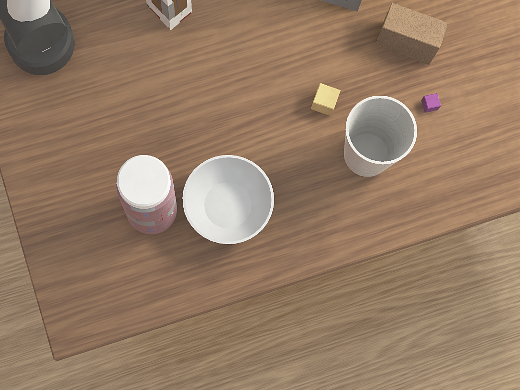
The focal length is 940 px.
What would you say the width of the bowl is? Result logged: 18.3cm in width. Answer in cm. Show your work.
Actual span ≈ 18.3 cm (your figure)
There's nothing to calculate: the width is 18.3 cm.
